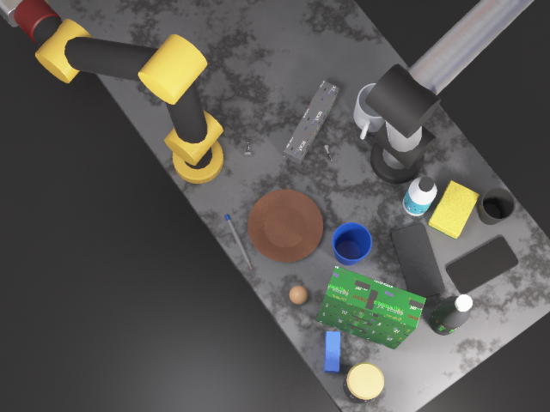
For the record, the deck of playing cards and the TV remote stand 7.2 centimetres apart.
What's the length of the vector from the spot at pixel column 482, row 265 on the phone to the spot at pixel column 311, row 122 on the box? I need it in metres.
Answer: about 0.48 m
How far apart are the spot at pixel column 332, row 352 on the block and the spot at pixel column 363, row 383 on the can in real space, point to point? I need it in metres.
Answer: about 0.11 m
